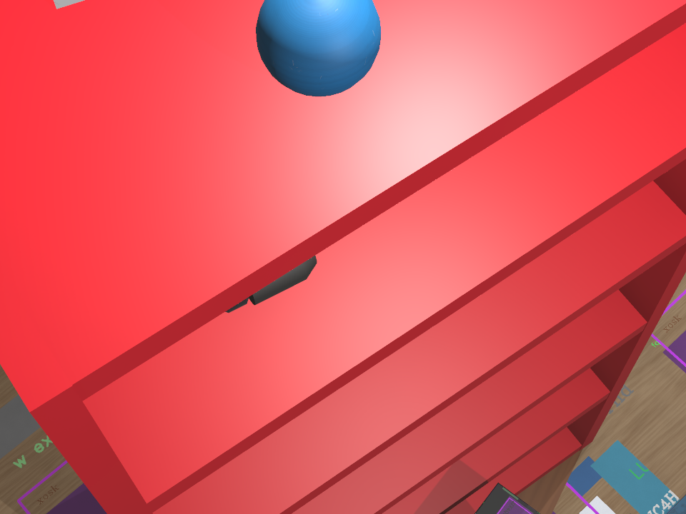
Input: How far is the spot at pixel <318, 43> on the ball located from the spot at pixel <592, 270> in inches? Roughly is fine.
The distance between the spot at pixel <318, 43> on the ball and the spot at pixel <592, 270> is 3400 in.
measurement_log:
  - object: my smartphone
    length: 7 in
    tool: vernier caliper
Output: 3400 in can't be right. It looks like about 13 in.
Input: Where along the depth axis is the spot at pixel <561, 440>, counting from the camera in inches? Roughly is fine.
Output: around 41 in
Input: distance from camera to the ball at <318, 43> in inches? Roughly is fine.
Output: around 14 in
